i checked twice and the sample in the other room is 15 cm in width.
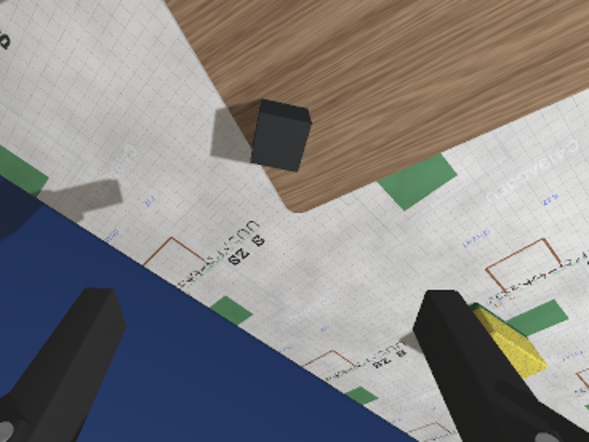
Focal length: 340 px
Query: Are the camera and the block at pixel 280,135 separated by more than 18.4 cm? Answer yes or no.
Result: Yes.
